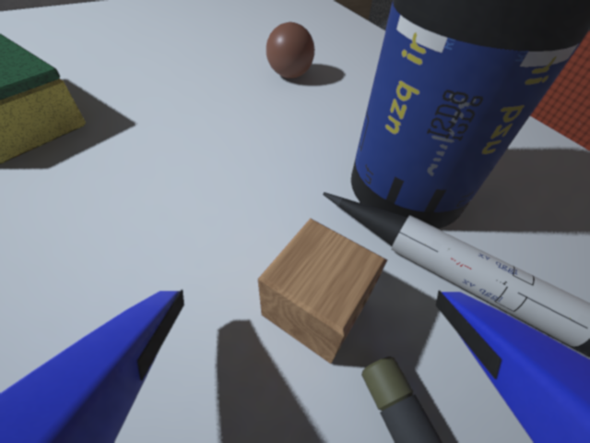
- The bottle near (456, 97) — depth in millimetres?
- 111mm.
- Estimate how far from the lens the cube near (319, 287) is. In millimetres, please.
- 106mm.
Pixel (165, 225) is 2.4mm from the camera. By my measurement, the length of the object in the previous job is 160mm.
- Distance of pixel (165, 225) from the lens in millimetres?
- I think there's been a mix-up: it looks like 163mm, not 2.4mm.
